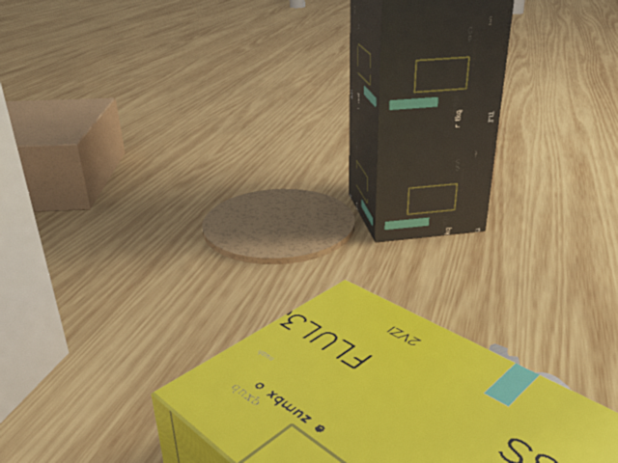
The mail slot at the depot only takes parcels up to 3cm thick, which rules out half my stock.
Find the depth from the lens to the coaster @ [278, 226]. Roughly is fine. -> 37cm
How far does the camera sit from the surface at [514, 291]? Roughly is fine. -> 31cm
